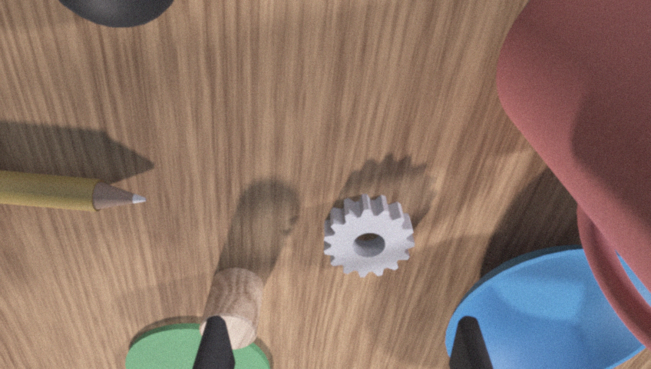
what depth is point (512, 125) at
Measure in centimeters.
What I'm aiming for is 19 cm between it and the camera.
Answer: 17.8
